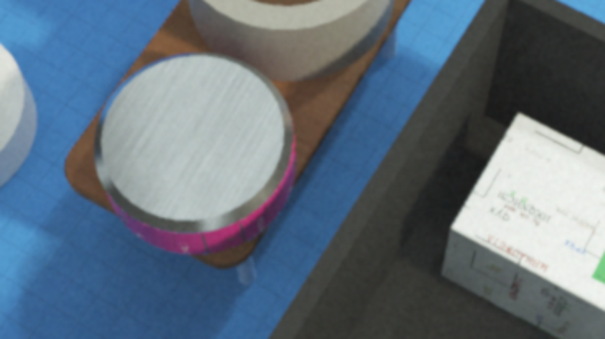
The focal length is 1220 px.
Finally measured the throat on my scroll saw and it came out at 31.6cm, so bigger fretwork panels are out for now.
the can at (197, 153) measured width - 8.3cm.
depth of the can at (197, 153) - 51.4cm.
